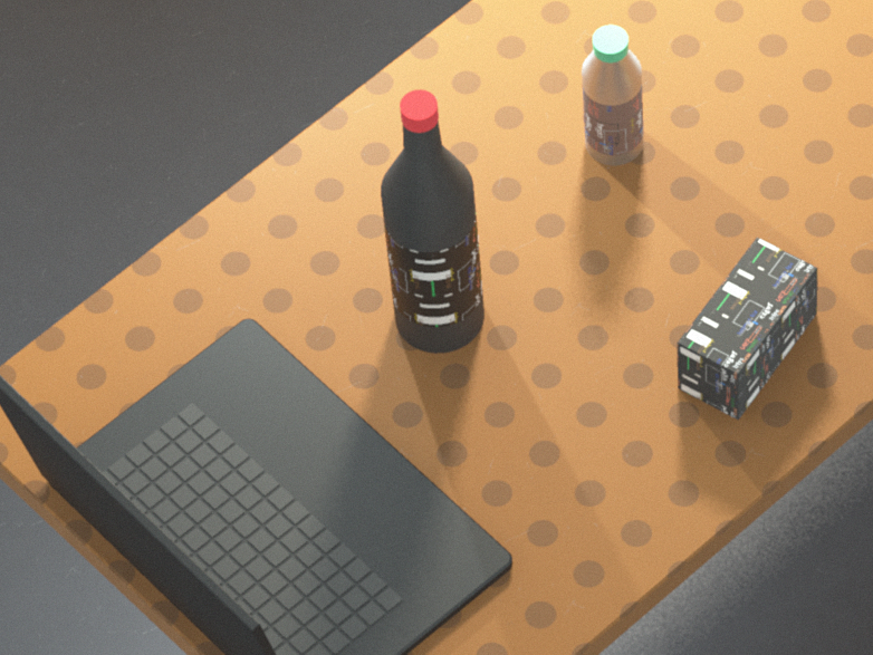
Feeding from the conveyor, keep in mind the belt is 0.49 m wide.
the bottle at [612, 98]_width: 0.05 m
